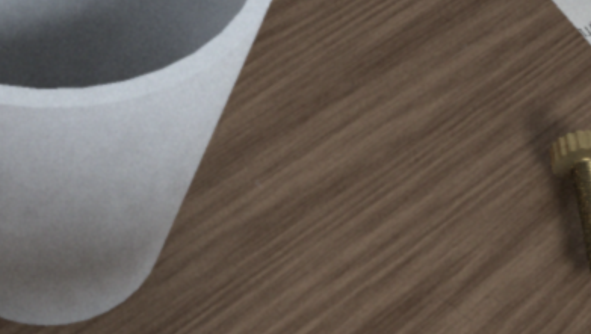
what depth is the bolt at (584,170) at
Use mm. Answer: 246
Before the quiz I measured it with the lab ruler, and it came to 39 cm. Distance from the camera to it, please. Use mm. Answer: 390
